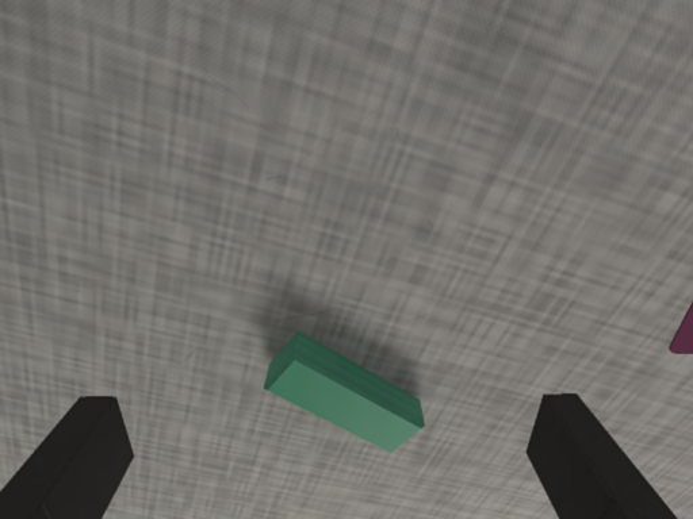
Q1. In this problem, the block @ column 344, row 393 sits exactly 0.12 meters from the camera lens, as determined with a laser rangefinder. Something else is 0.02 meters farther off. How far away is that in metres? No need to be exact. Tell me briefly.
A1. Going by the figure you gave, it's 0.14 meters.

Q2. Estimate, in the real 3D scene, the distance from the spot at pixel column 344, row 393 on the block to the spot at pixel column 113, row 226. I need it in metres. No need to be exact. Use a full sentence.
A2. A straight line from the spot at pixel column 344, row 393 on the block to the spot at pixel column 113, row 226 would be 0.08 meters long.

